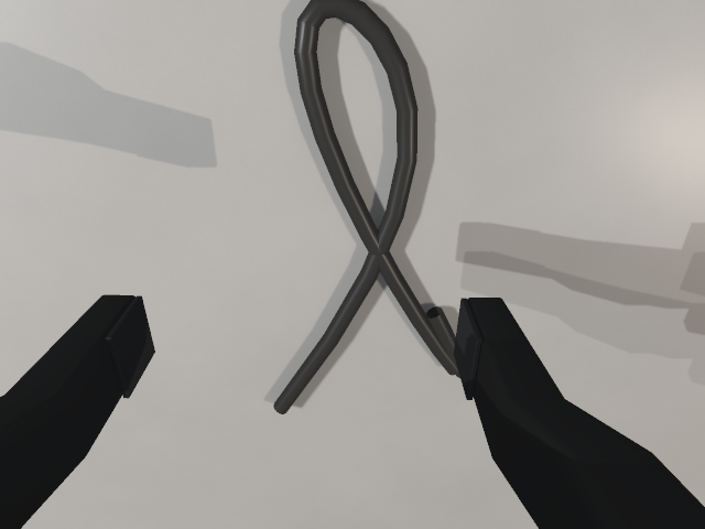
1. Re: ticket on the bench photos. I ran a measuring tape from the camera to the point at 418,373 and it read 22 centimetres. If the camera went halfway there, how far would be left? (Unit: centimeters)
11
